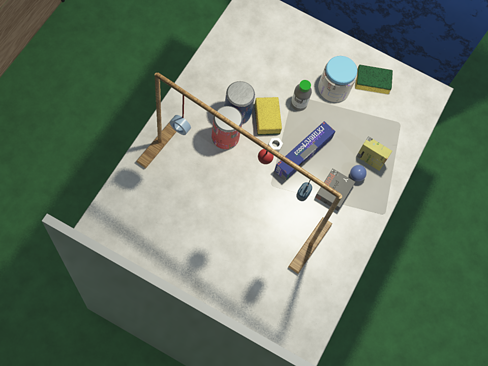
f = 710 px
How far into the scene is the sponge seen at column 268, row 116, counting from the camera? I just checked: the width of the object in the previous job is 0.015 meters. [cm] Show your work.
Real size ≈ 6.5 cm
Edge pixels: (256, 117), (280, 114)
Size in the image = √((280 - 256)² + (117 - 114)²) = 24 px
Distance = focal length · real size / size in the image = 710 · 6.5 / 24 = 192.3 cm
